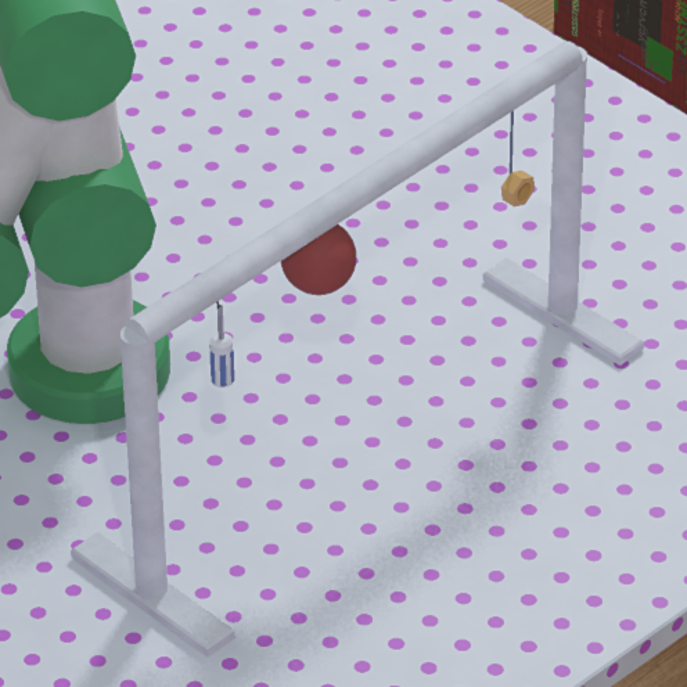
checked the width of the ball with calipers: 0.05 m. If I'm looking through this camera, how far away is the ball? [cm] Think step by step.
Physical size = 5.0 cm (from the question)
Endpoints: (294, 285), (353, 246)
Apparent size = √((353 − 294)² + (285 − 246)²) = 71 px
Focal length ≈ 4030 px
Distance from the camera = focal length × physical size / apparent size = 4030 × 5.0 / 71 = 283.8 cm
